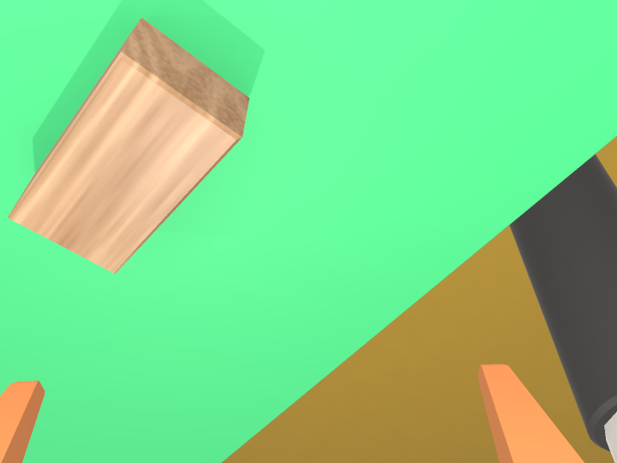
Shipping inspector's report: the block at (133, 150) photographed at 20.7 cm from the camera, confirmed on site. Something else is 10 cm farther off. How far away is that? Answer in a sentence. Going by the figure you gave, it's 30.7 cm.
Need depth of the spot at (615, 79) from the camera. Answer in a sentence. The distance between the lens and the spot at (615, 79) is 22 cm.
